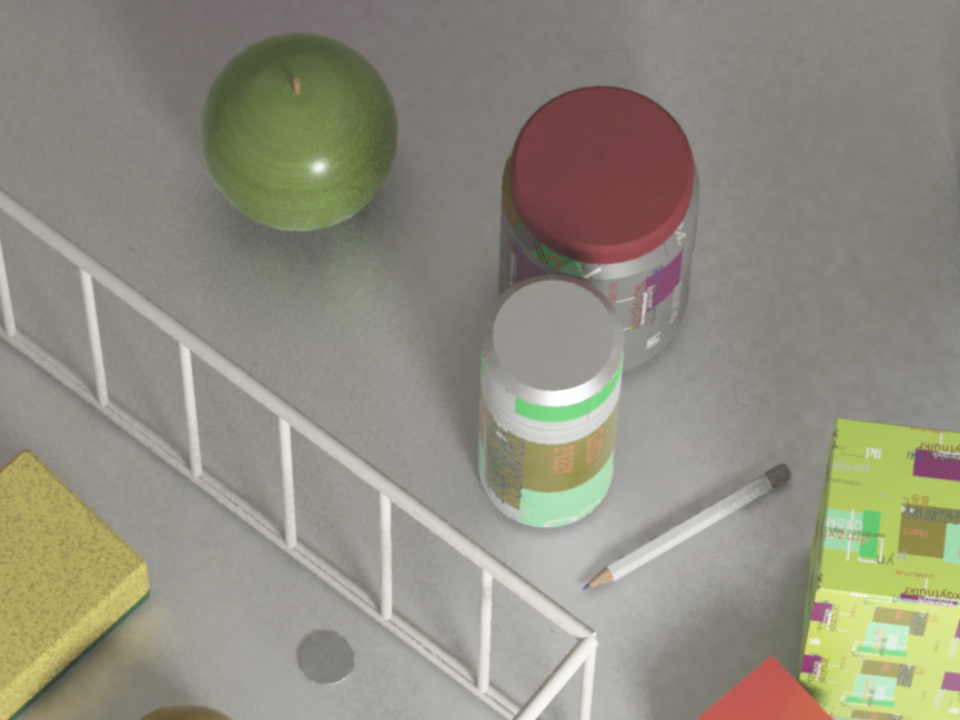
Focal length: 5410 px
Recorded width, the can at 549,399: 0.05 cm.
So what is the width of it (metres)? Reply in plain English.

Roughly 0.05 meters. The 0.05 cm figure must have the wrong number or unit.

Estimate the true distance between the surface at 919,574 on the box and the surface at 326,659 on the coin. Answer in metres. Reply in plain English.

I get 0.26 meters.

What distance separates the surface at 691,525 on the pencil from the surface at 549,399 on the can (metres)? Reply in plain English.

That's roughly 0.14 meters.

